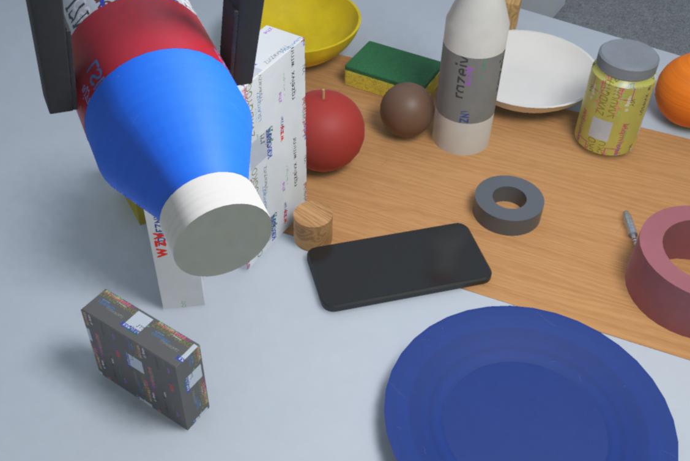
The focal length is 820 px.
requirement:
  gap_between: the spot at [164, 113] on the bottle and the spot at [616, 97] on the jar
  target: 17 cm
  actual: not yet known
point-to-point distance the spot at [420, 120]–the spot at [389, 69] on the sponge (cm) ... 11
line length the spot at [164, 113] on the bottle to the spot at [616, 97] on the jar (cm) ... 65
